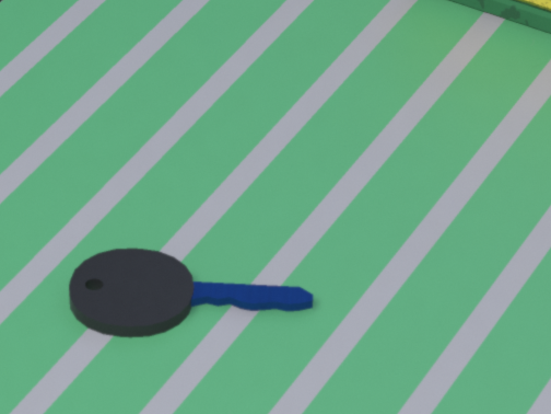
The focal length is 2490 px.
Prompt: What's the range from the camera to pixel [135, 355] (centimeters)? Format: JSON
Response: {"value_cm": 52.8}

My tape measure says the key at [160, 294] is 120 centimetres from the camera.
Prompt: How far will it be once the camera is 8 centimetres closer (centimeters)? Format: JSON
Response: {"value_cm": 112}

